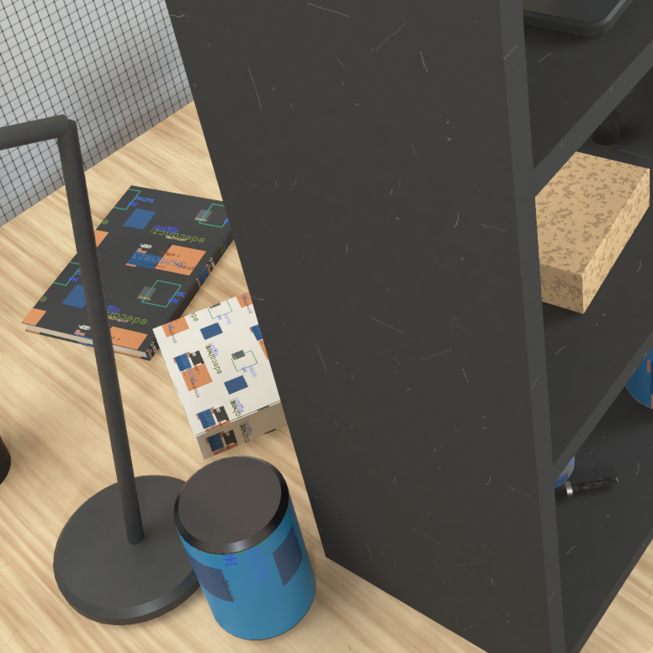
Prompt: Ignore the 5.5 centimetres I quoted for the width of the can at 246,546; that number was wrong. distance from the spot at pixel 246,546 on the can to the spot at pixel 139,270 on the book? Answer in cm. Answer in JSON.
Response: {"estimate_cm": 40.3}

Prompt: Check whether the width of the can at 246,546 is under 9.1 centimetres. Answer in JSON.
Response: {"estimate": true}

